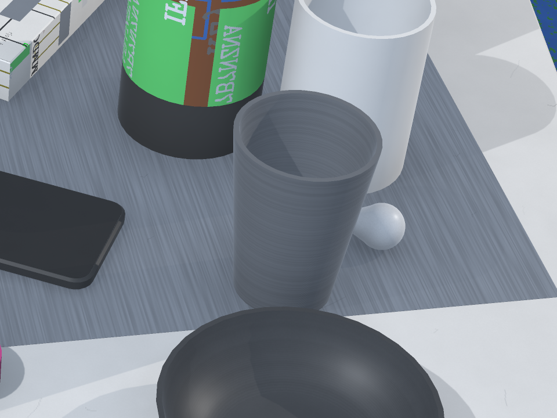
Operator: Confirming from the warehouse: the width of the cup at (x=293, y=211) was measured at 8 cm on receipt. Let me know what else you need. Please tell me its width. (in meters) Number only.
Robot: 0.08
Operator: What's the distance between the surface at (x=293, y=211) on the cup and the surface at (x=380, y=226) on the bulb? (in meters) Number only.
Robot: 0.125
